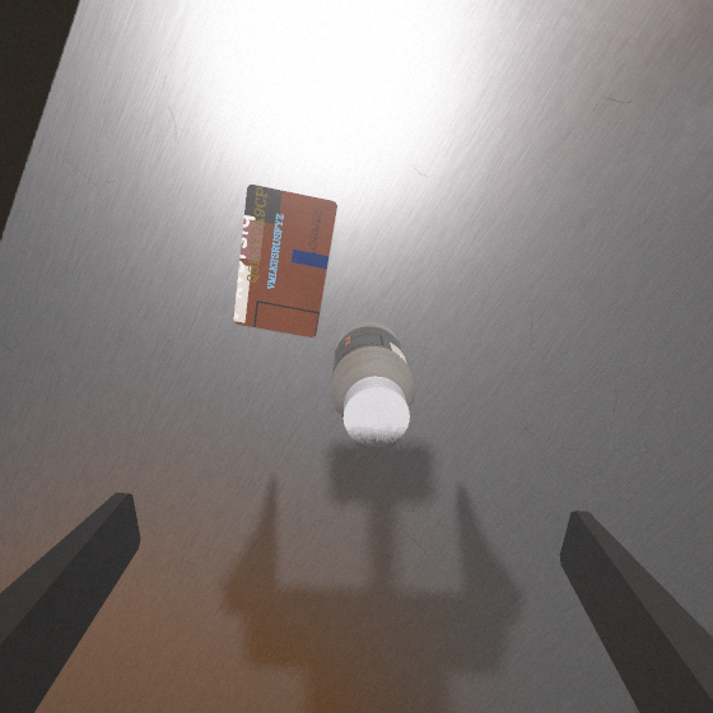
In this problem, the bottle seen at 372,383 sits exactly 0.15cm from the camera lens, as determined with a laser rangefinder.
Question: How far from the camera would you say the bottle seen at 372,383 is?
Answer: It looks closer to 18.6cm, so I'd double-check that 0.15cm.

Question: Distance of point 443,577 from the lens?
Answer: About 34cm.

